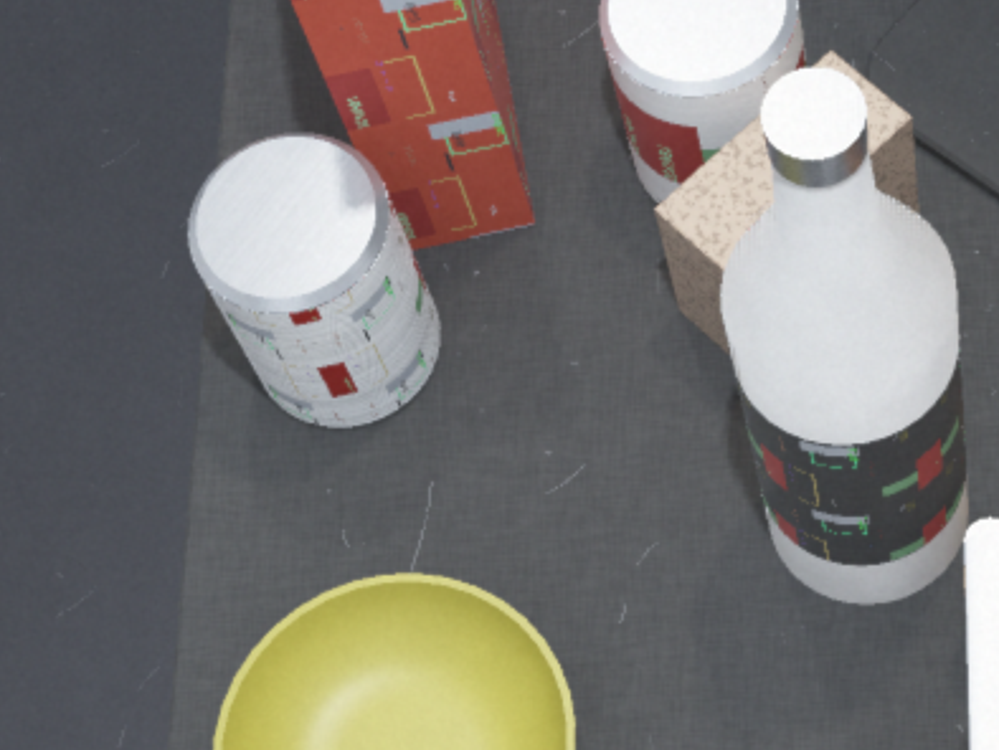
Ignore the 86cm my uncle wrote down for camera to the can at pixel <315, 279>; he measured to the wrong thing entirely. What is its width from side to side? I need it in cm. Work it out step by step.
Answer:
Distance from the camera ≈ 106.8 cm
Edge pixels: (230, 323), (405, 236)
Size in pixels = √((405 − 230)² + (323 − 236)²) = 195 px
Focal length ≈ 2930 px
Actual size = distance from the camera × size in pixels ÷ focal length = 106.8 × 195 ÷ 2930 = 7.1 cm
